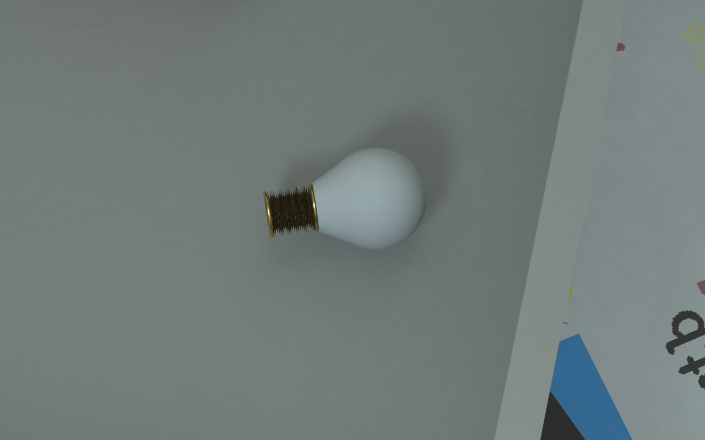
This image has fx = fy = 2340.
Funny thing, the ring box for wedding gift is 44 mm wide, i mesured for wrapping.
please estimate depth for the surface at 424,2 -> 700 mm
